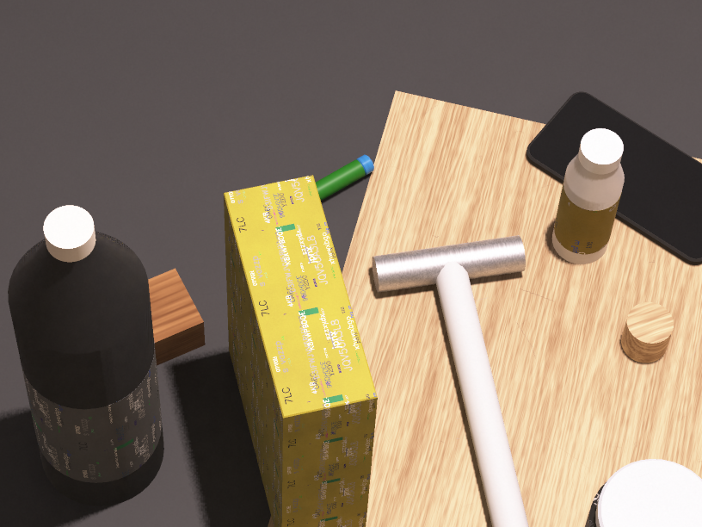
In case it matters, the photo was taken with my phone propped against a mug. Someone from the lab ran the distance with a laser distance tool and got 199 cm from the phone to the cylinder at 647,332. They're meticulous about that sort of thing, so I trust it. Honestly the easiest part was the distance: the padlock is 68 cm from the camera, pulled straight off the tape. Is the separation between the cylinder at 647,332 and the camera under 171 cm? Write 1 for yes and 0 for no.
0
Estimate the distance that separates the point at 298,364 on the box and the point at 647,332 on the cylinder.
41 cm
